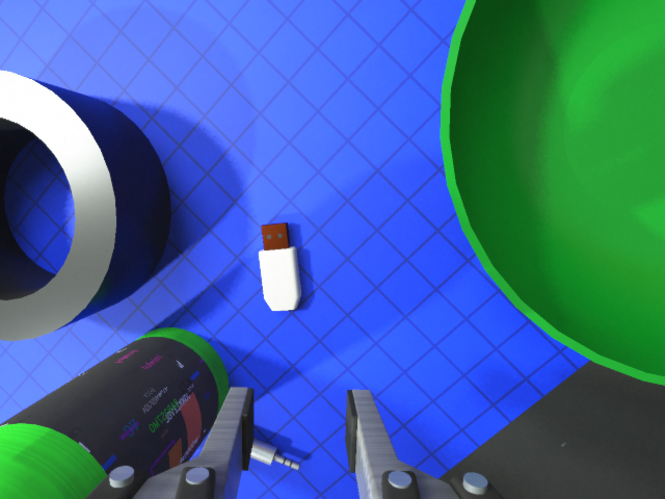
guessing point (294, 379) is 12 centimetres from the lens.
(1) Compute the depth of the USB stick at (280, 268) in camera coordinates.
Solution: 21.2 centimetres
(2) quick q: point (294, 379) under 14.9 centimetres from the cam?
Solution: Nope
